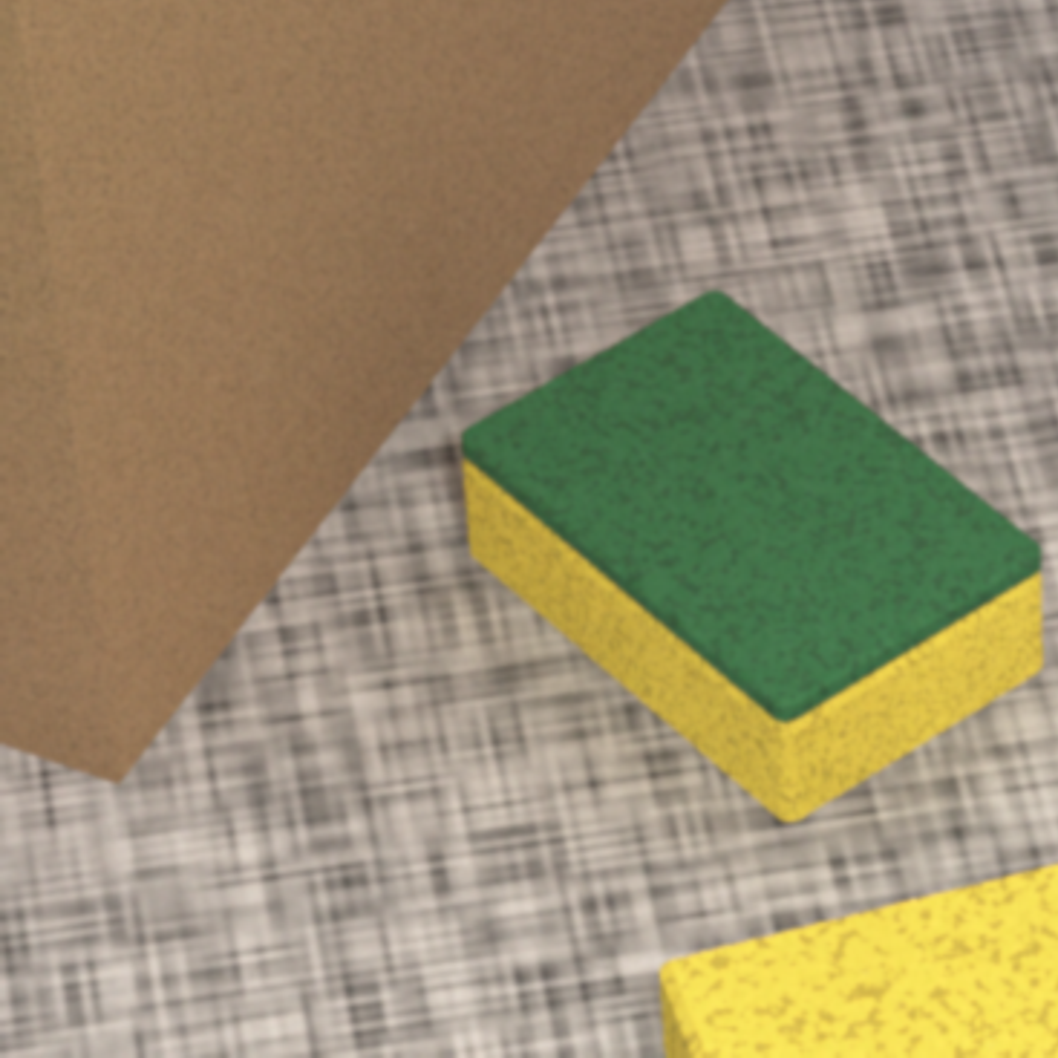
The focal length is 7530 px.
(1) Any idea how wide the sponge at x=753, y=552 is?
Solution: About 0.2 ft
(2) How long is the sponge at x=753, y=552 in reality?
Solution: About 0.3 ft
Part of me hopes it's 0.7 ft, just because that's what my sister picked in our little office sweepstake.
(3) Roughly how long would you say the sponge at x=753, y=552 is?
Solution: About 0.3 ft
